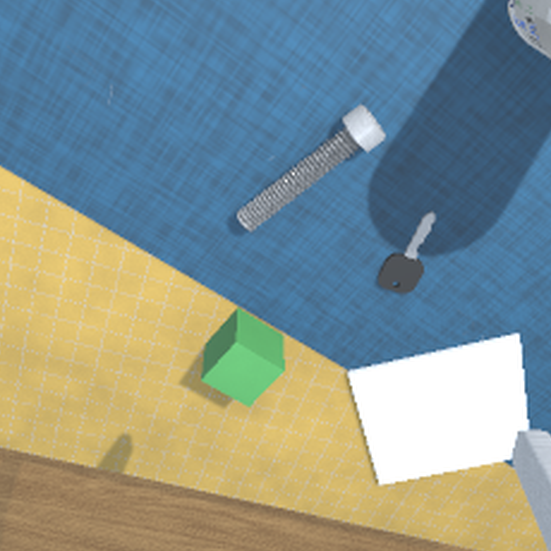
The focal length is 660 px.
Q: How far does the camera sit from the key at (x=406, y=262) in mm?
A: 337
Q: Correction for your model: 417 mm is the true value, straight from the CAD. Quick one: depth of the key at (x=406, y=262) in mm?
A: 417
